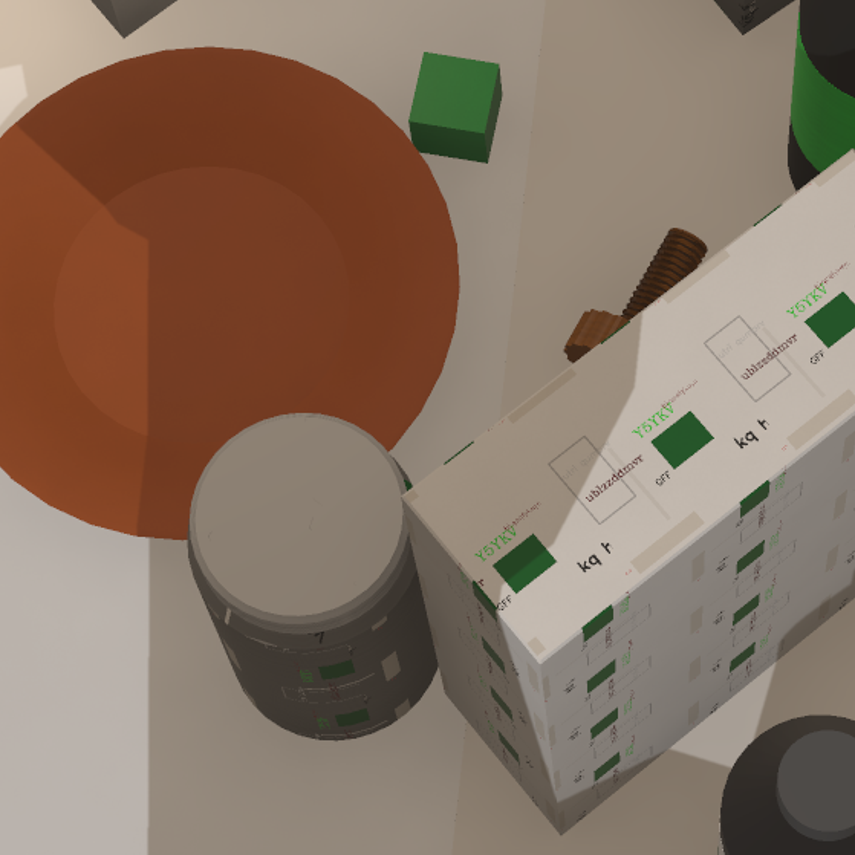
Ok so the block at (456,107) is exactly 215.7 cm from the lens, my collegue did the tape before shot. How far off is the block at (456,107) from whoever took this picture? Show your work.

Distance from the camera ≈ 215.7 cm (from the question)
There's nothing to calculate: the depth is 215.7 cm.
